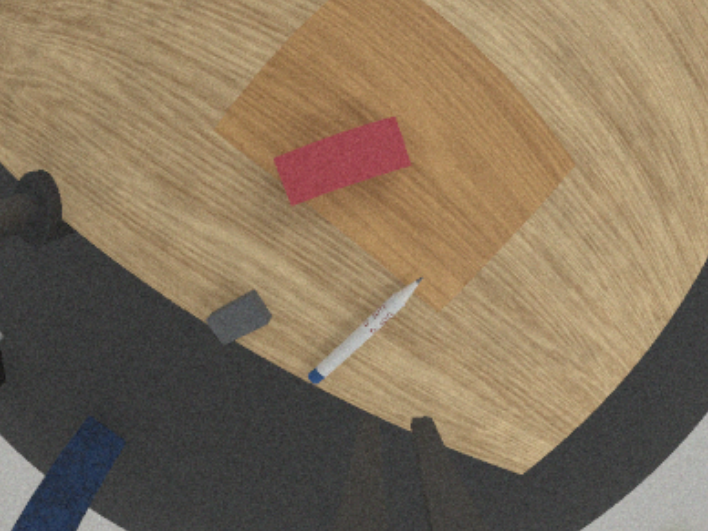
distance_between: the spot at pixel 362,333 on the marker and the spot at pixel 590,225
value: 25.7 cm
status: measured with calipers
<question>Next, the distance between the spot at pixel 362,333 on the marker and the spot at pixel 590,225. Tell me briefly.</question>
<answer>25.7 cm, going by the figure you gave.</answer>
